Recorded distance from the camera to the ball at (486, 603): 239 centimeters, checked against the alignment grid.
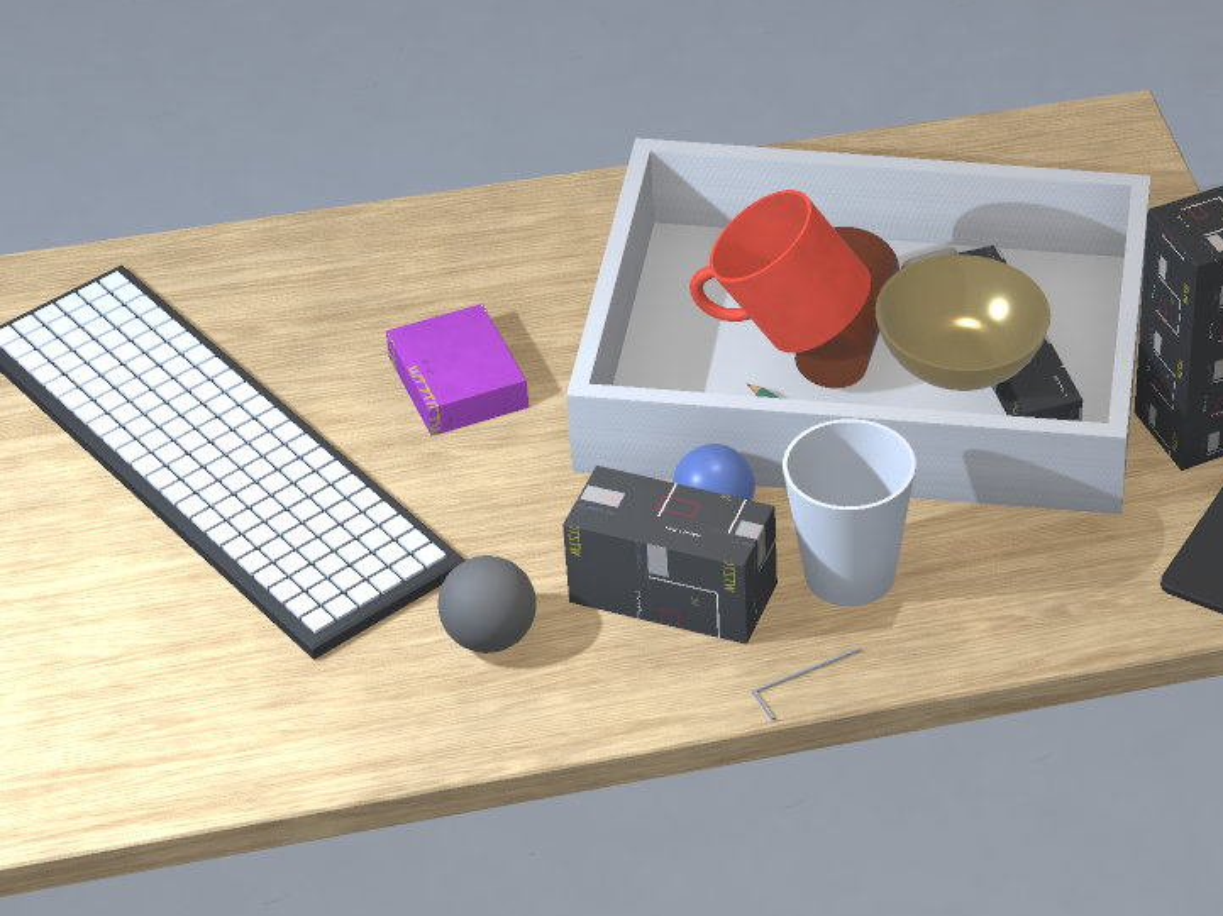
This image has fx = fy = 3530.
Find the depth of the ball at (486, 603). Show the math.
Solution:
Distance from the camera ~ 239.0 cm, as given
No estimate is needed, so the answer is 239.0 cm.
